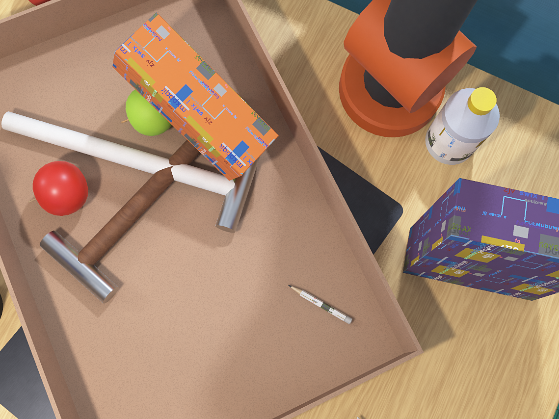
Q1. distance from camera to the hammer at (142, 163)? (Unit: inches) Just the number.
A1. 33.2

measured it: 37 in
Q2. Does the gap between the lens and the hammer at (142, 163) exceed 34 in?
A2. Yes

